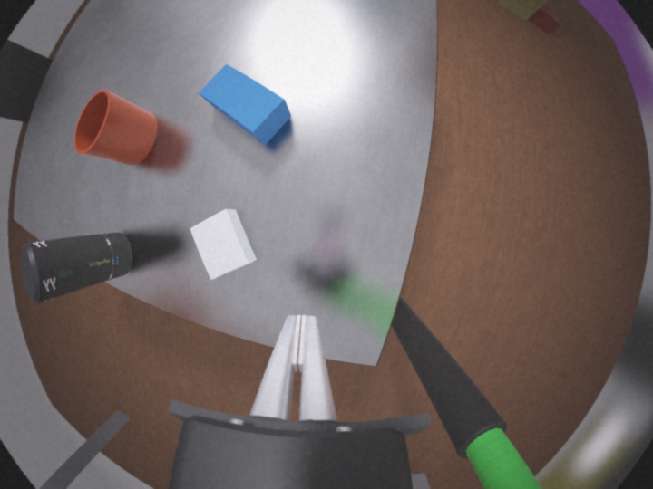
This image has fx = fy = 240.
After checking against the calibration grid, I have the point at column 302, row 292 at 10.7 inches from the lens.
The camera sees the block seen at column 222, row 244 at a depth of 9.4 inches.
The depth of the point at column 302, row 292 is 10.7 inches.
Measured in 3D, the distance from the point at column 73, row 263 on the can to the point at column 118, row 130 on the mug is 6.6 inches.
